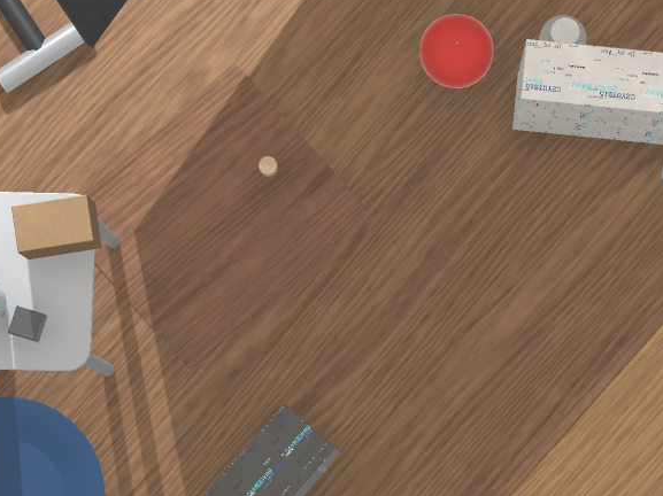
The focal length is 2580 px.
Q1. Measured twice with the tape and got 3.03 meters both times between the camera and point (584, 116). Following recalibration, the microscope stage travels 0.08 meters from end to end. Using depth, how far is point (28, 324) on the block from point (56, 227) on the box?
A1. It comes to 0.12 meters.

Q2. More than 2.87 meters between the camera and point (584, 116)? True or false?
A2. True.

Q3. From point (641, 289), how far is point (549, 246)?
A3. Straight line: 0.12 meters.

